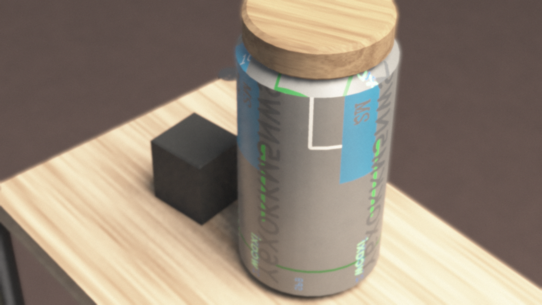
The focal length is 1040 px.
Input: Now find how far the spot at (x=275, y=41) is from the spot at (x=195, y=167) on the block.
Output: 11.3 centimetres
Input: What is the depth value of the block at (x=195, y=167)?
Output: 48.5 centimetres
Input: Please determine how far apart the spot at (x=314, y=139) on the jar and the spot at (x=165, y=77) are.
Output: 224.3 centimetres
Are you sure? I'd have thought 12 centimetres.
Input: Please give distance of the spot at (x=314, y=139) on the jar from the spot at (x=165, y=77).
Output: 224.3 centimetres
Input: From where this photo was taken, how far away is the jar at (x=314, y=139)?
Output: 40.8 centimetres
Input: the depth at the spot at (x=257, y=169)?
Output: 43.1 centimetres
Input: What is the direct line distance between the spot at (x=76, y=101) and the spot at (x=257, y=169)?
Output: 217 centimetres
